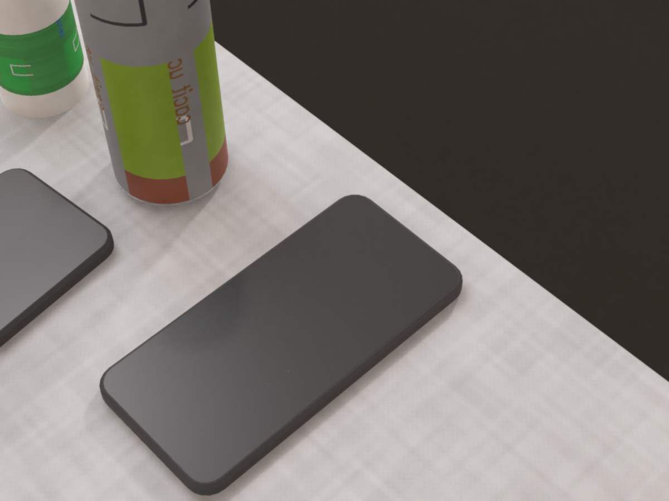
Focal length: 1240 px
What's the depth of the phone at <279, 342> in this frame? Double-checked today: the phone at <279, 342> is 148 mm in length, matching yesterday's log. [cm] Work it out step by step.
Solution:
Actual size = 14.8 cm (as stated)
Edge pixels: (146, 445), (408, 229)
Size in pixels = √((408 − 146)² + (445 − 229)²) = 340 px
Depth = focal length × actual size ÷ size in pixels = 1240 × 14.8 ÷ 340 = 54.0 cm
